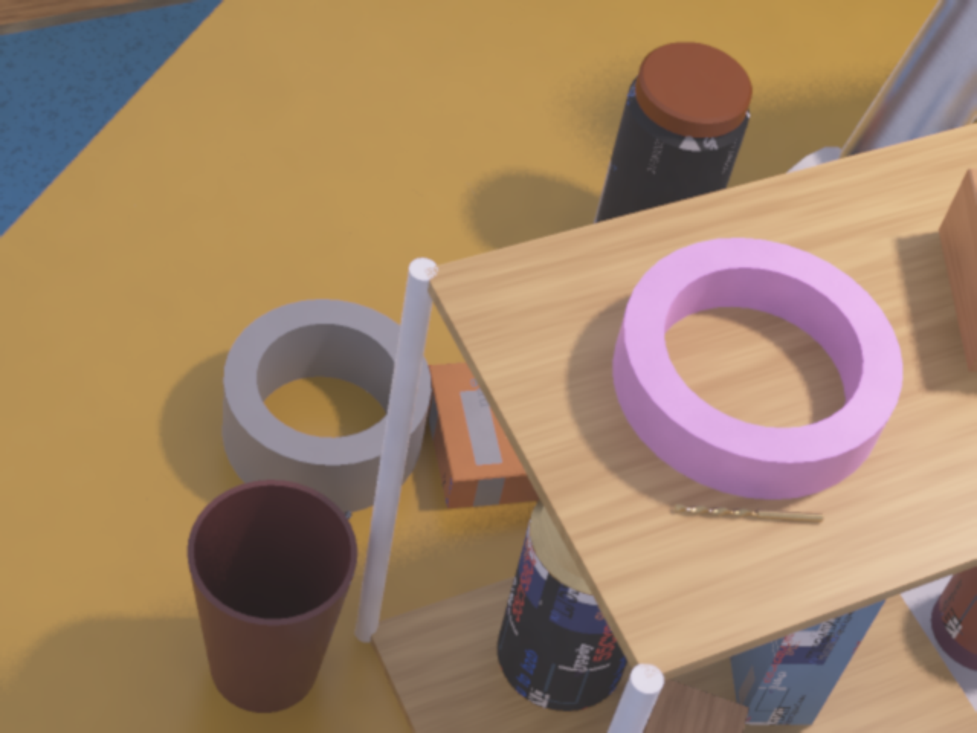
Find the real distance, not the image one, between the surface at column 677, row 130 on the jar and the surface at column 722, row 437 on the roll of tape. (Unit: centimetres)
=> 37.3
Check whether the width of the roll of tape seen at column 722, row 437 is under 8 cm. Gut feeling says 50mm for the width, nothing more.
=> Nope.
